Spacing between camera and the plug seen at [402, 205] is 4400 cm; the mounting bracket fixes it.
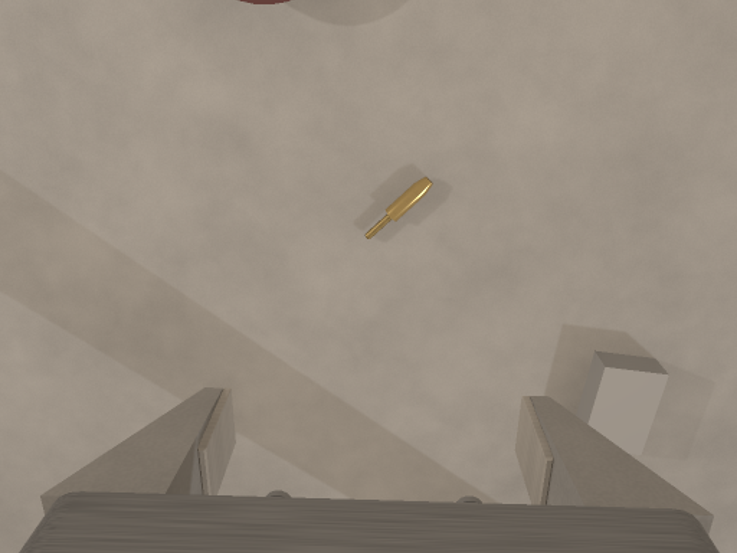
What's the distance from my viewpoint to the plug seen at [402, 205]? About 31.1 cm, going by the photo. Is 4400 cm a typo?
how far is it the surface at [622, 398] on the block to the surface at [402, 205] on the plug roughly 16.8 cm
